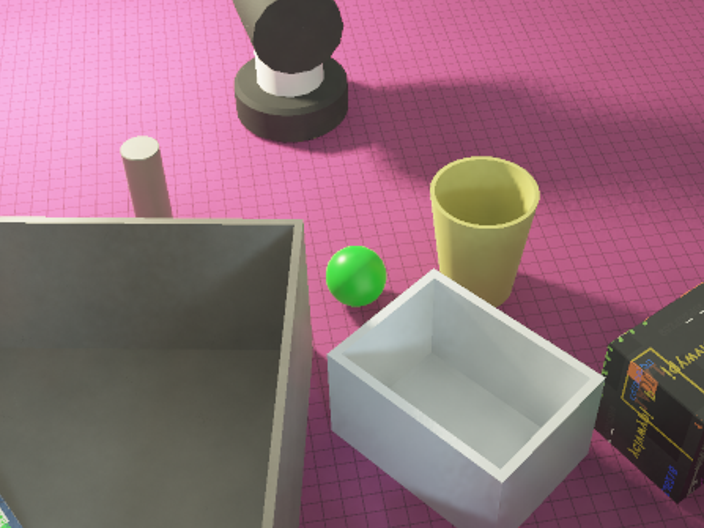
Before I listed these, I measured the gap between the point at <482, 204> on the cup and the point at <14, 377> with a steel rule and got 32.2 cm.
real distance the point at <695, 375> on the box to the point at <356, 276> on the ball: 22.4 cm
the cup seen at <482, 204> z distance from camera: 71.2 cm
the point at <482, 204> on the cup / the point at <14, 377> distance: 32.2 cm
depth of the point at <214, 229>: 61.4 cm
